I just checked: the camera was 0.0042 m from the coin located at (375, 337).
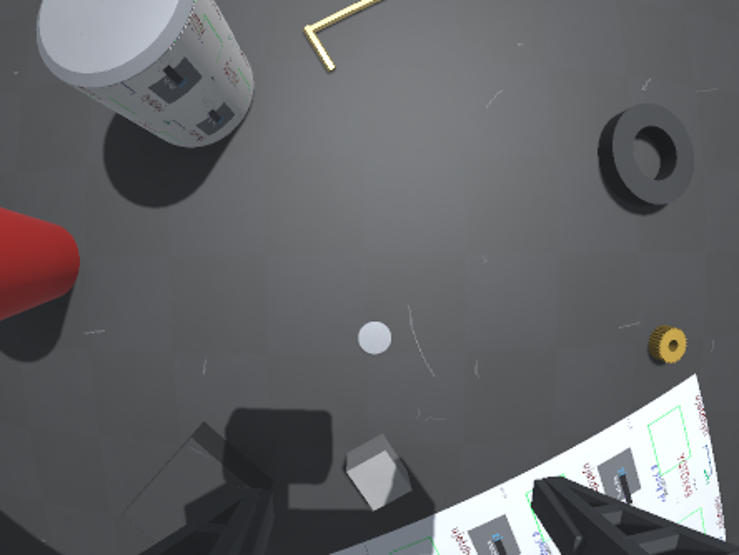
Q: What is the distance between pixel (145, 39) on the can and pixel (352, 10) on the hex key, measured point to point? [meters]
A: about 0.15 m
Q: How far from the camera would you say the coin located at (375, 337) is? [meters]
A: I think there's been a mix-up: it looks like 0.28 m, not 0.0042 m.
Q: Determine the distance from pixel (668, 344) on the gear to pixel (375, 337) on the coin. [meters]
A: about 0.18 m
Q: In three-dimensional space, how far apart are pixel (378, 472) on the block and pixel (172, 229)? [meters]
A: about 0.17 m
